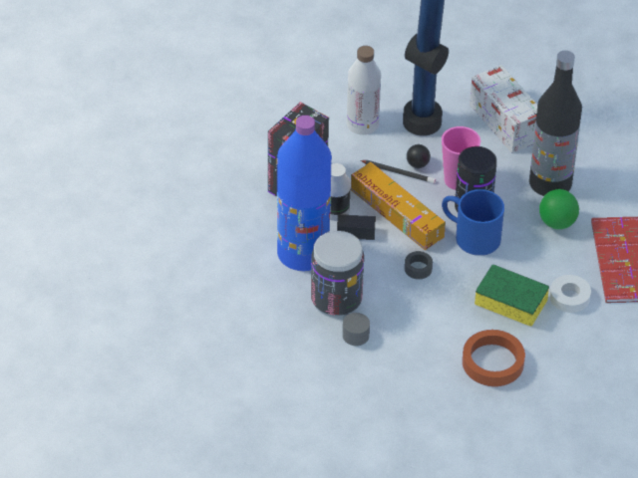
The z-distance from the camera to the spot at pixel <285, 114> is 4.5 metres.
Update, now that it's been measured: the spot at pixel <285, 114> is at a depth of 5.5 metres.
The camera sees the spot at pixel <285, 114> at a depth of 5.5 metres.
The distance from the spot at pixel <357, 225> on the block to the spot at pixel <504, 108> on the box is 0.4 metres.
